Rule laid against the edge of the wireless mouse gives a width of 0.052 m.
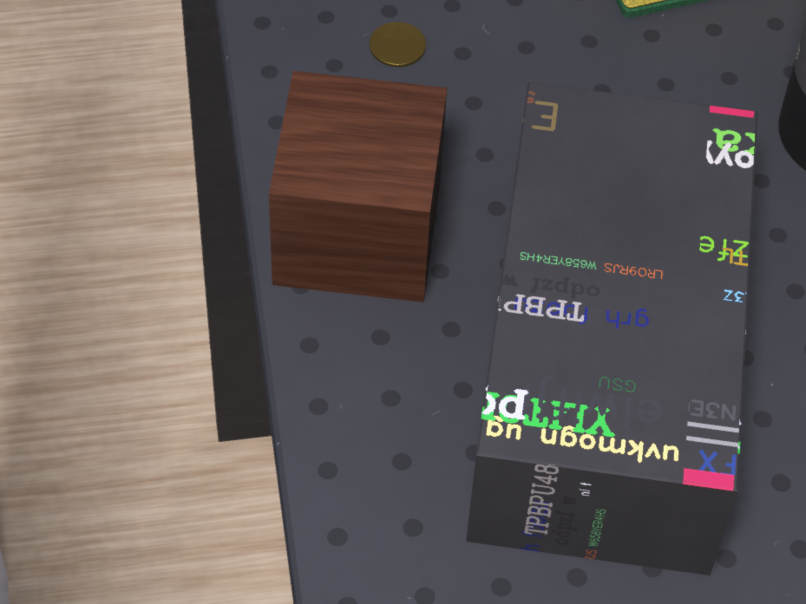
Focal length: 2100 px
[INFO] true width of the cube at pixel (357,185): 0.064 m
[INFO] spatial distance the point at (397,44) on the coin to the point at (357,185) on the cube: 0.139 m
